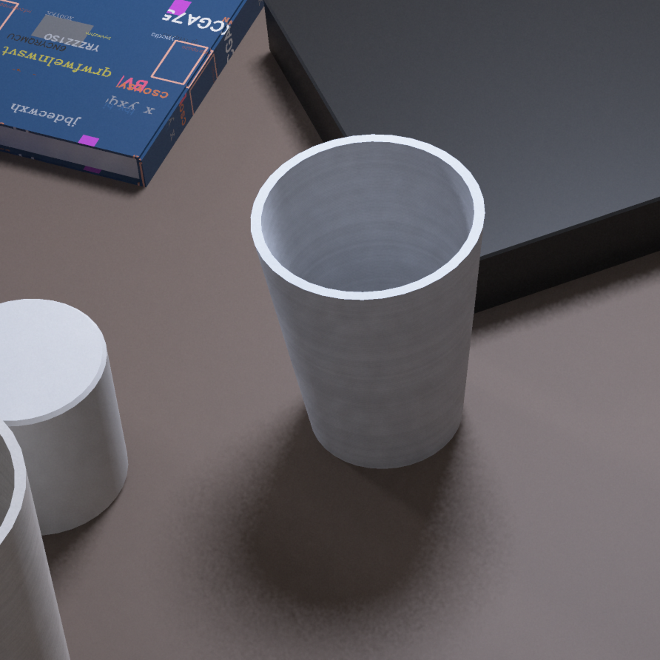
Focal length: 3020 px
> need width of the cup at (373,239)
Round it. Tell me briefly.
roughly 6 cm
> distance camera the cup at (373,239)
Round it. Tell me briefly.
Roughly 90 cm.
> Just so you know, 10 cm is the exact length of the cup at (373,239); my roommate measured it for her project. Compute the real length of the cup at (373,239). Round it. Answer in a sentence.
That's given as 10 cm.
